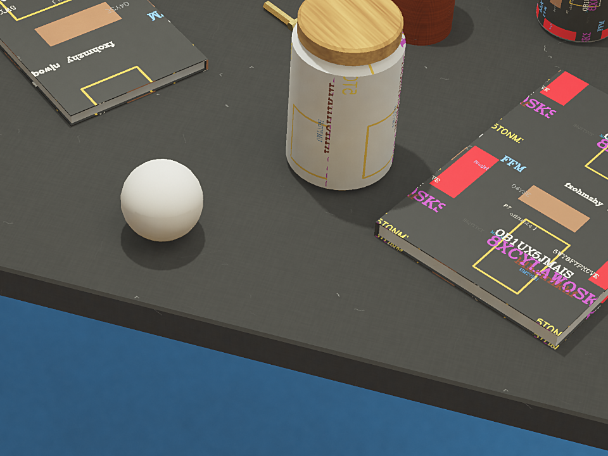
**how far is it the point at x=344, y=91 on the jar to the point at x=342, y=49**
Approximately 0.033 metres.

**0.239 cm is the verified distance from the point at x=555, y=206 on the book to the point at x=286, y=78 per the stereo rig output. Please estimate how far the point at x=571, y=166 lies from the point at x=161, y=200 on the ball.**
Approximately 0.304 metres.

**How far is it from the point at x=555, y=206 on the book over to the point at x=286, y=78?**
I think there's been a mix-up: it looks like 0.239 metres, not 0.239 cm.

